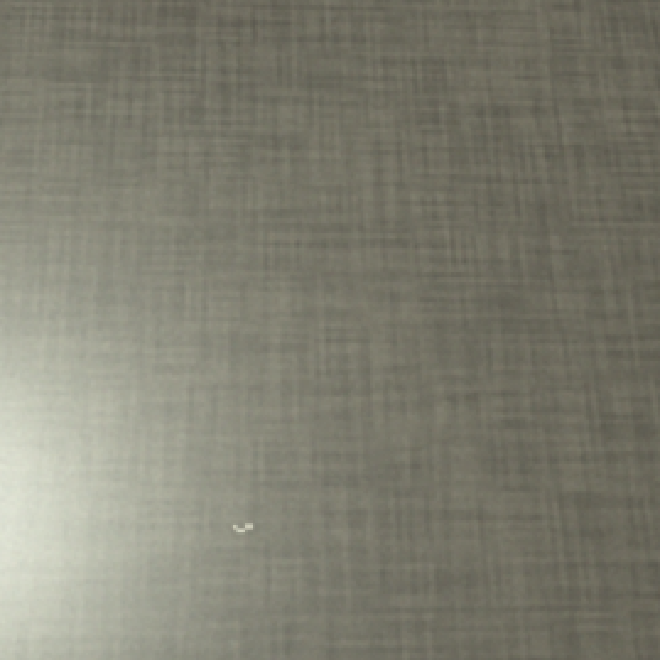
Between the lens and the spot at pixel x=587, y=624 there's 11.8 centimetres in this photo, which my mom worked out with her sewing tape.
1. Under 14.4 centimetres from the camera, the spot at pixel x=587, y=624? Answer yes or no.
Yes
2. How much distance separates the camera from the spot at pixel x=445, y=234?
13.4 centimetres
